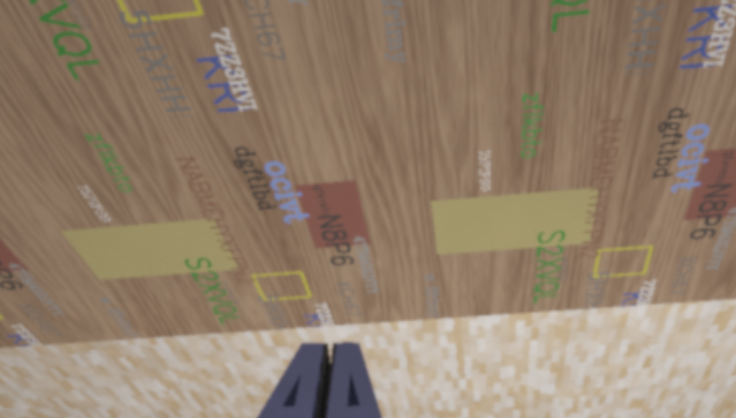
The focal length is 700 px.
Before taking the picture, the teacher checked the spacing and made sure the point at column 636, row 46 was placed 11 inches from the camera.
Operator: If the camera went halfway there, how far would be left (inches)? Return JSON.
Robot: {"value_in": 5.5}
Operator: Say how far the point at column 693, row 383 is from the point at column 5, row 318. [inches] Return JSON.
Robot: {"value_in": 70.7}
